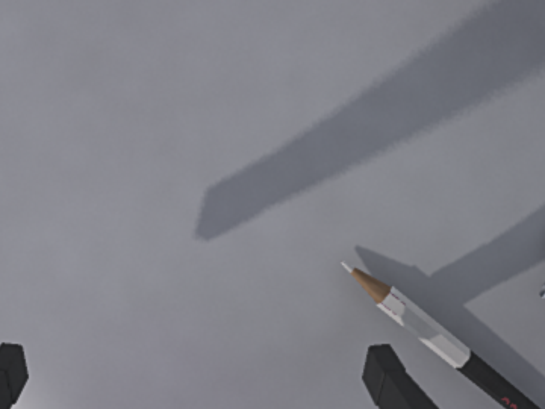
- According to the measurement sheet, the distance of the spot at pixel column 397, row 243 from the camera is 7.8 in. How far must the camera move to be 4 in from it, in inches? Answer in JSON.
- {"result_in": 3.8}
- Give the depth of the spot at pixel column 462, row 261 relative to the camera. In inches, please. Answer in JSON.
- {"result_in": 7.7}
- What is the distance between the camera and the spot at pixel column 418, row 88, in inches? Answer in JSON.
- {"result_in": 7.6}
